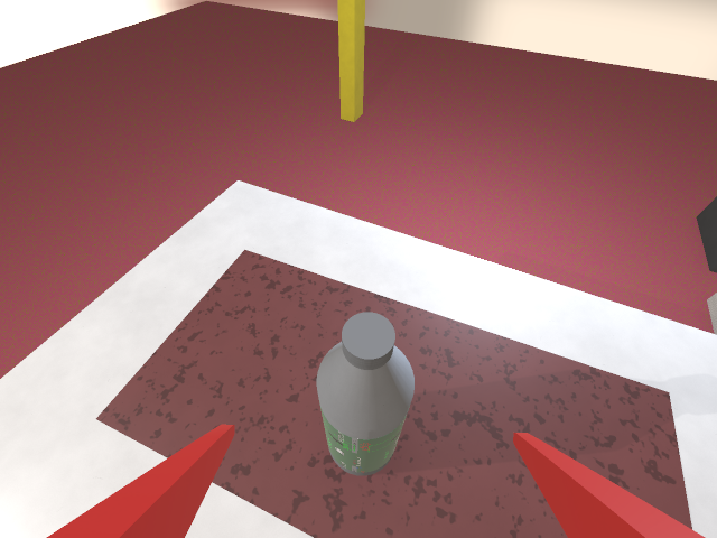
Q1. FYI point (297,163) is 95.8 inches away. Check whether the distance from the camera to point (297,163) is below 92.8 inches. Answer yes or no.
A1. No

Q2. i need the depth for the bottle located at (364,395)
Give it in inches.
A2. 8.7 inches

